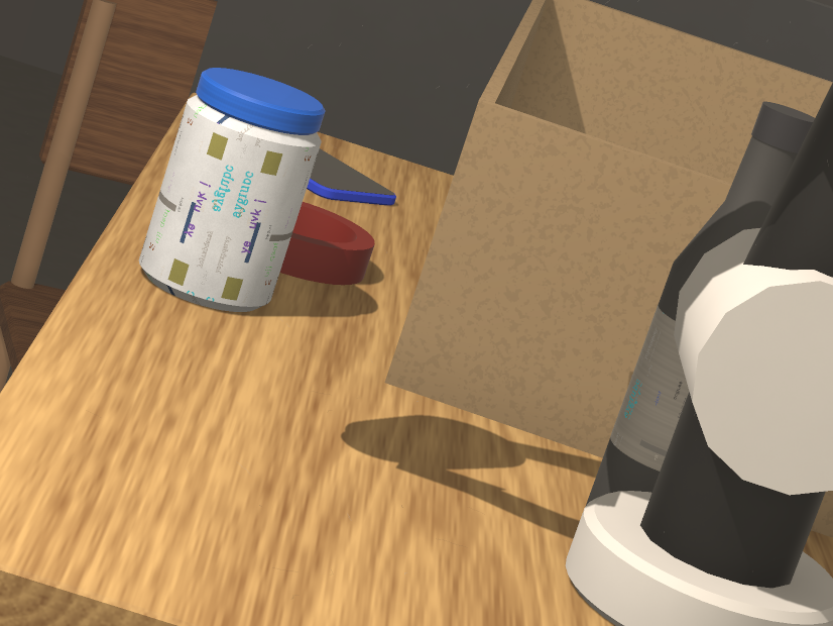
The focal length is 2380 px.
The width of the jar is 0.08 m.
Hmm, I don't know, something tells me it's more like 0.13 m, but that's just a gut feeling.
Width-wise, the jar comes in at 0.08 m.
